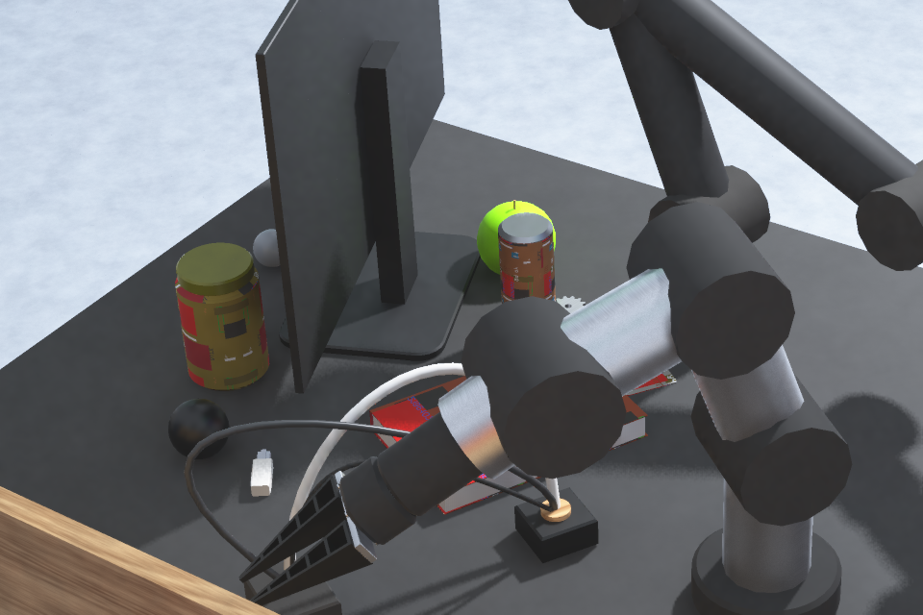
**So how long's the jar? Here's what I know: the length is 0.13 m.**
0.13 m

